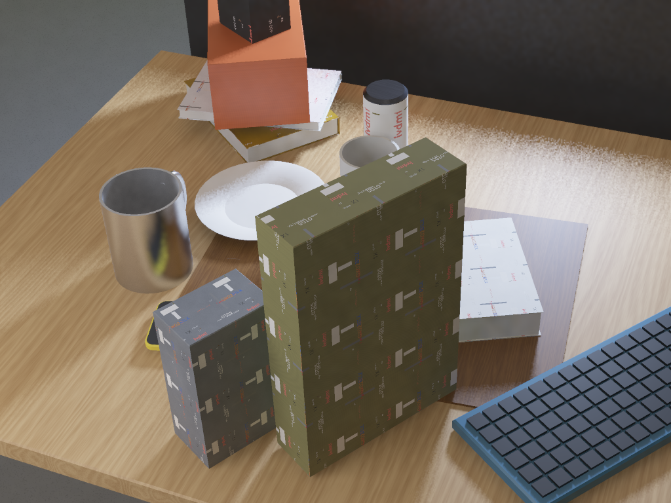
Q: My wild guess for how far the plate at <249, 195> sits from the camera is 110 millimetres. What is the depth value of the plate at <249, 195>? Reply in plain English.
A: It's 1390 millimetres away.
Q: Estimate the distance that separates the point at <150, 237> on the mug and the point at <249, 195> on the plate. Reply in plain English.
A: Straight line: 205 millimetres.
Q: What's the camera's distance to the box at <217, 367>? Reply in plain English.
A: 1001 millimetres.
